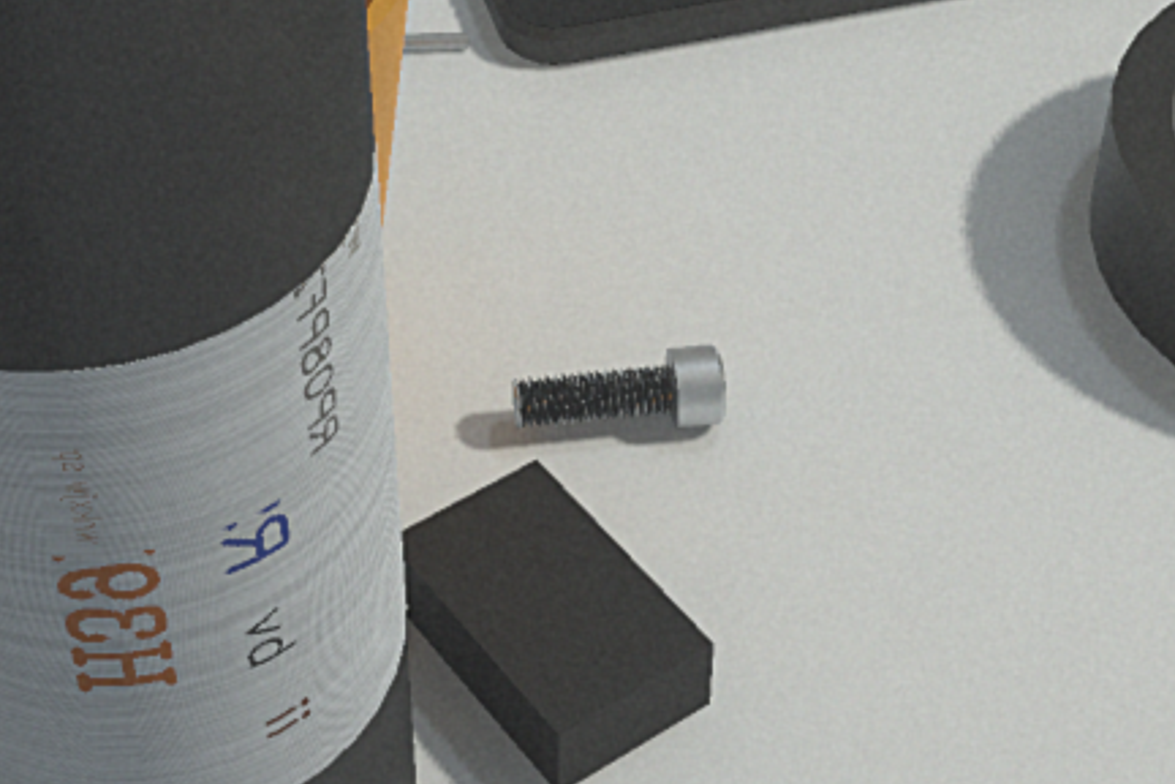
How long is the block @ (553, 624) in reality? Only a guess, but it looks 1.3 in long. 1.7 in
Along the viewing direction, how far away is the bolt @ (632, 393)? 15 in
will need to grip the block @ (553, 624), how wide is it 1.1 in
